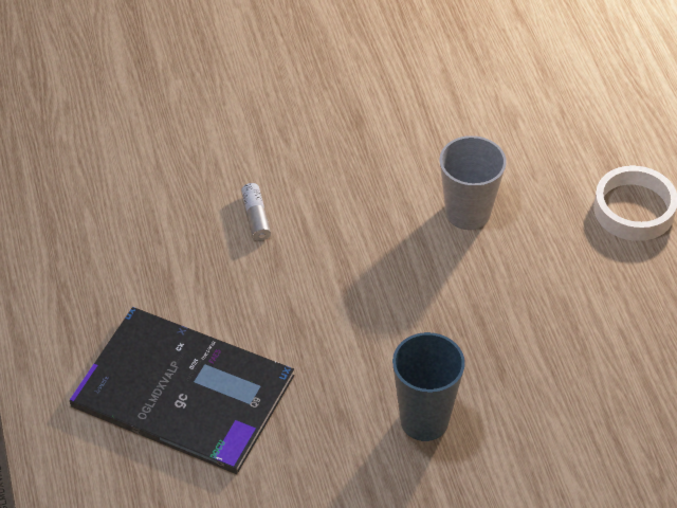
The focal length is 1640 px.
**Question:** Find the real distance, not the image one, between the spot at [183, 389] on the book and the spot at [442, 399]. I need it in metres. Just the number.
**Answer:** 0.28

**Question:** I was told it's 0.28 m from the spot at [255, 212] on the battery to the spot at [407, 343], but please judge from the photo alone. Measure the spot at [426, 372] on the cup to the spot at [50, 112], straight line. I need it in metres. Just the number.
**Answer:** 0.6

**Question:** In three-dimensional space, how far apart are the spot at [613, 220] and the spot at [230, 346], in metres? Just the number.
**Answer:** 0.45

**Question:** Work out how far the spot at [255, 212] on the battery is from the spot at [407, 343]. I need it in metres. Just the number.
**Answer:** 0.3

